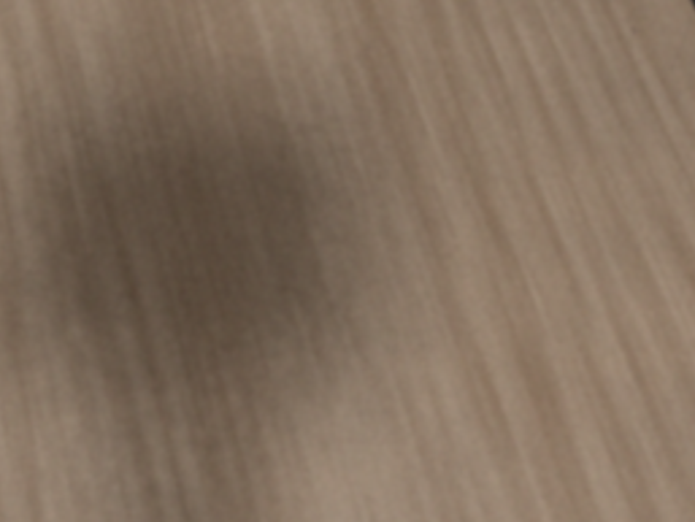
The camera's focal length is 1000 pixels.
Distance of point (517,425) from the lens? around 16 cm
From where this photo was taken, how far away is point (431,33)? around 19 cm
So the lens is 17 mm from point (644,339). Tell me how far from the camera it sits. About 17 cm, going by the photo. Is 17 mm a typo?
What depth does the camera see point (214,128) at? around 18 cm
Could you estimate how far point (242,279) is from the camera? around 17 cm
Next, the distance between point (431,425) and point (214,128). around 7 cm
